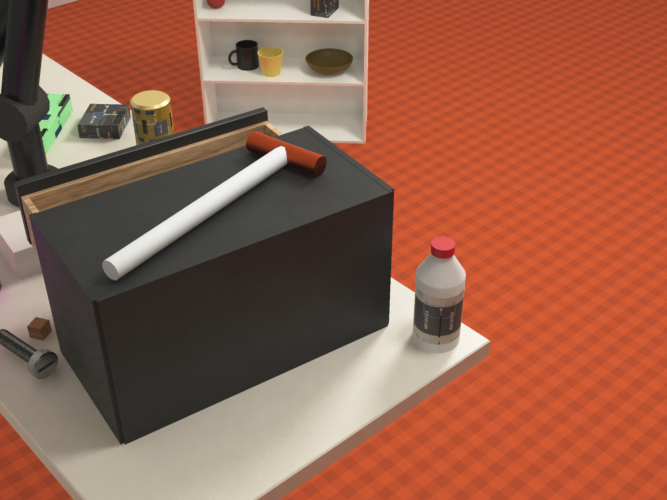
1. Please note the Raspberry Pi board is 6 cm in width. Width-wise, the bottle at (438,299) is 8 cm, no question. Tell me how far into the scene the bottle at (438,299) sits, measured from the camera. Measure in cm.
154
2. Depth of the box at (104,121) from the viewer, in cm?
221
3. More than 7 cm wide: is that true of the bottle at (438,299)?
yes
